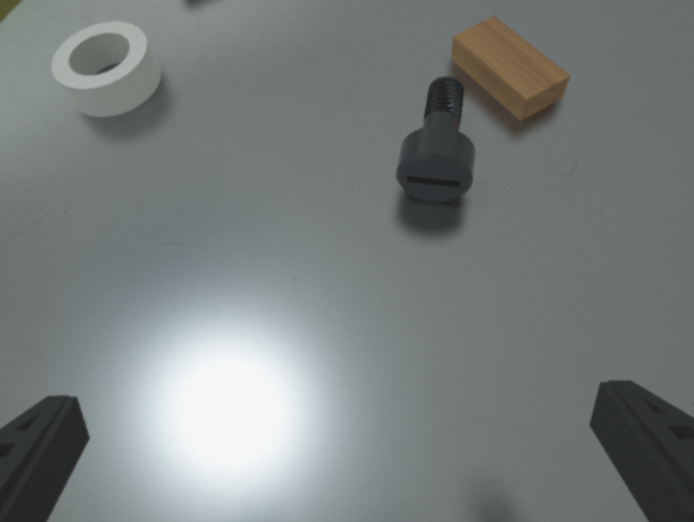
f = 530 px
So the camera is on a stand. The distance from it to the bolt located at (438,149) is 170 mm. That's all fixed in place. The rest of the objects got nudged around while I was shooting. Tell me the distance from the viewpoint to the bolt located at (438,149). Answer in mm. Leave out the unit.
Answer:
170
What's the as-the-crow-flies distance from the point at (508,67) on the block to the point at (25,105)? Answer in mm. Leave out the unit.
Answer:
211
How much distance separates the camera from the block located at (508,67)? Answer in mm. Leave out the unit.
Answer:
206
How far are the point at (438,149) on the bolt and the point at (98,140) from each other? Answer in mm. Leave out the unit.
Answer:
145
